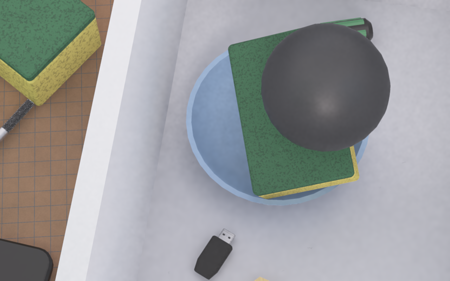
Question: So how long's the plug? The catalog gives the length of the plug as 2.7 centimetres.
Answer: 2.7 centimetres

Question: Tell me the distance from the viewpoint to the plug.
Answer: 57 centimetres

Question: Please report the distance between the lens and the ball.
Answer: 48.9 centimetres

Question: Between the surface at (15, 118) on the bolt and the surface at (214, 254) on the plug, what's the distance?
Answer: 13 centimetres

